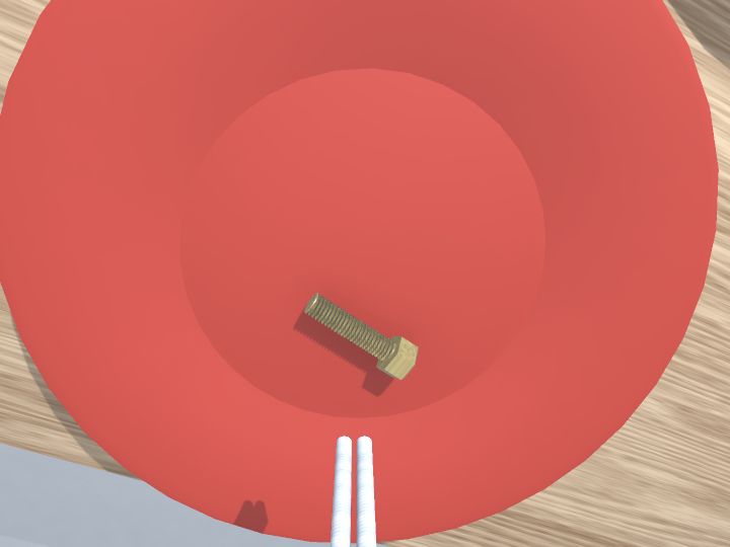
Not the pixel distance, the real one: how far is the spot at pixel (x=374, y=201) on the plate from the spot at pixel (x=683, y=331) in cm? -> approx. 11 cm
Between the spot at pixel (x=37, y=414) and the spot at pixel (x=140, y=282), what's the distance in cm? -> approx. 7.4 cm
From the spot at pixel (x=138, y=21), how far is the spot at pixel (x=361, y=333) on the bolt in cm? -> approx. 10.6 cm
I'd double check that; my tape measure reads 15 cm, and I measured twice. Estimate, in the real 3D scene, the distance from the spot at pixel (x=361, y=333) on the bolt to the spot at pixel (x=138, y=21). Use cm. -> 15 cm
